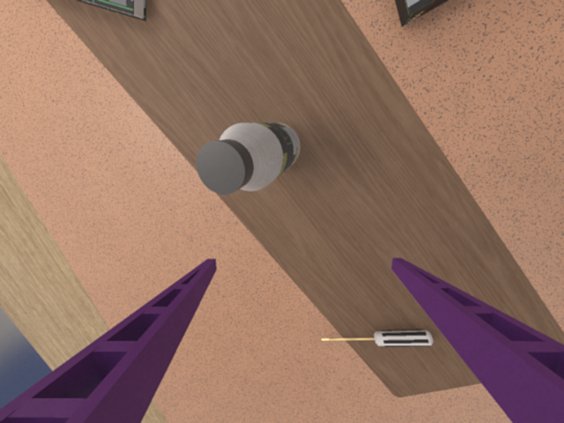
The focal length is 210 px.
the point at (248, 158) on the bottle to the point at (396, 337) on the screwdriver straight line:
0.286 m
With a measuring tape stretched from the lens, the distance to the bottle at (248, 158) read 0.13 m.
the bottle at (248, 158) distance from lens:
0.13 m
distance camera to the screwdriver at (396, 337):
0.286 m
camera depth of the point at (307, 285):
0.309 m
